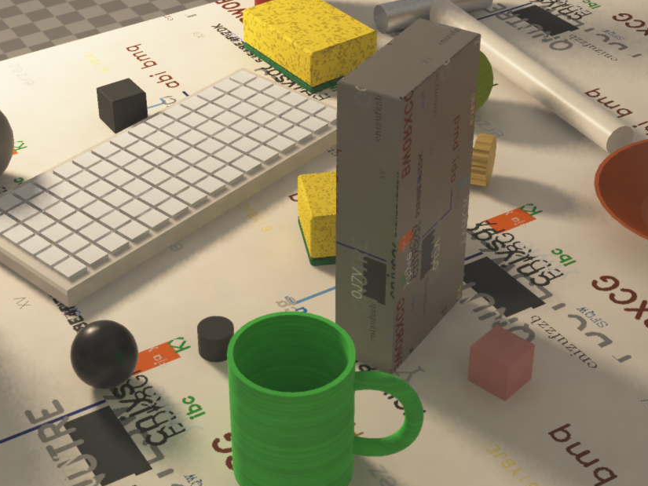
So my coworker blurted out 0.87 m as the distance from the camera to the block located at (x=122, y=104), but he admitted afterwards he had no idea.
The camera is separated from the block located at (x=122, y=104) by 1.03 m.
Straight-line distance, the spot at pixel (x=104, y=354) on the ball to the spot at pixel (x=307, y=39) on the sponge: 0.41 m.
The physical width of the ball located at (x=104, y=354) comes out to 0.04 m.
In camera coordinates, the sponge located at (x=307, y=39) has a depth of 1.08 m.
